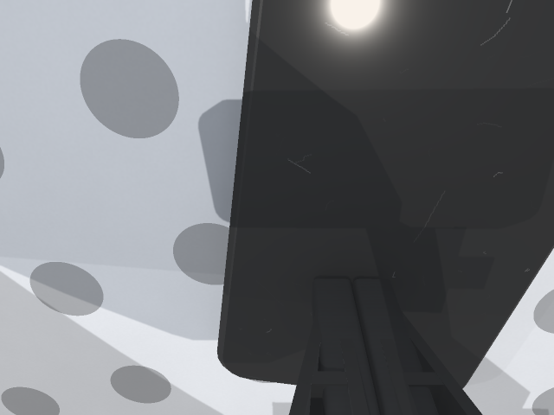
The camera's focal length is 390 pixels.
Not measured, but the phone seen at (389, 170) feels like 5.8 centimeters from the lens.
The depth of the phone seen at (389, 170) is 8.3 centimeters.
